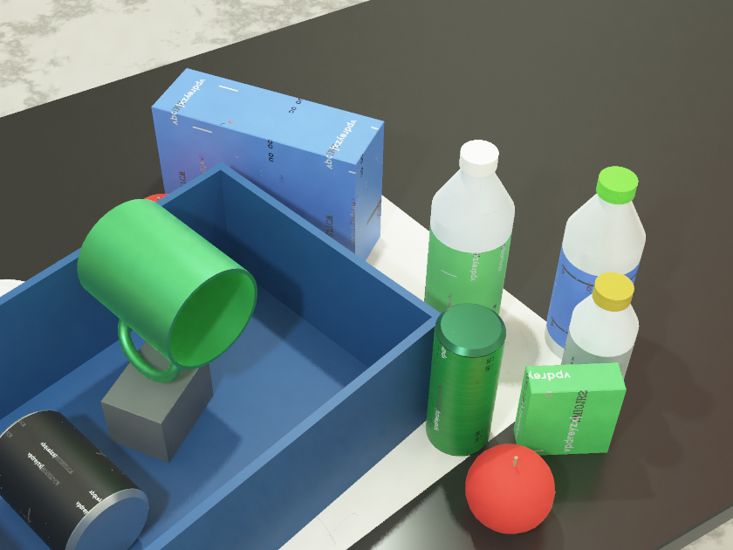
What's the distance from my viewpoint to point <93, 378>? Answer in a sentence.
The camera sees point <93, 378> at a depth of 0.934 metres.
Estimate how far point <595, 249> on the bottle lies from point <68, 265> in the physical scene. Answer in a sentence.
In the real scene, point <595, 249> on the bottle and point <68, 265> are separated by 0.419 metres, point to point.
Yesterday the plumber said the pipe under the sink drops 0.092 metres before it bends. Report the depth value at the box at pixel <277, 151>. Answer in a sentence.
In camera coordinates, the box at pixel <277, 151> has a depth of 0.949 metres.
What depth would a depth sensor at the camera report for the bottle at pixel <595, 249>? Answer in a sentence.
The camera is separated from the bottle at pixel <595, 249> by 0.862 metres.
